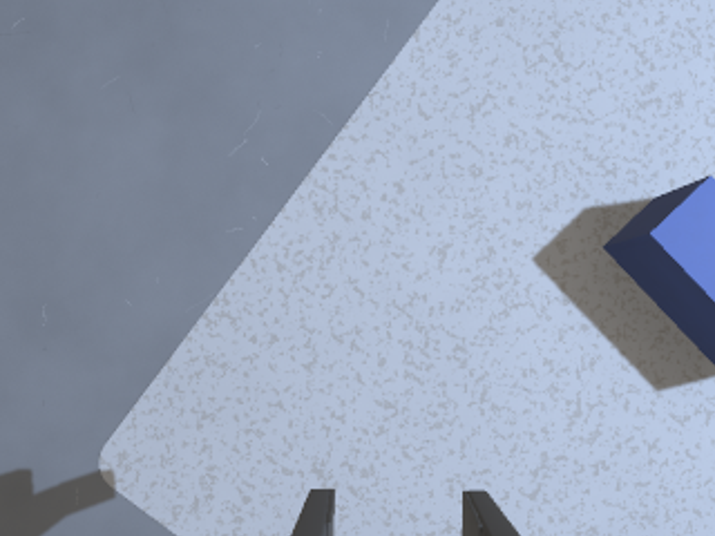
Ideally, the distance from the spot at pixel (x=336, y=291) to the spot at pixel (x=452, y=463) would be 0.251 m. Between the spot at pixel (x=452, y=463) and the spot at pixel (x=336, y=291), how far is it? 0.104 m
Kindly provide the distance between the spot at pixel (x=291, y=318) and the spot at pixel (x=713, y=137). 0.231 m
